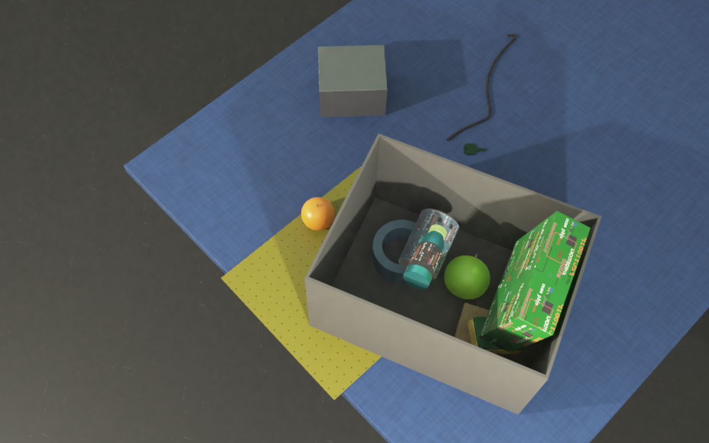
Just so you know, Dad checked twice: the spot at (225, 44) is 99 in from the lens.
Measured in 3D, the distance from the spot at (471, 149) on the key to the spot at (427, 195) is 8 in.
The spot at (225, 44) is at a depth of 99 in.
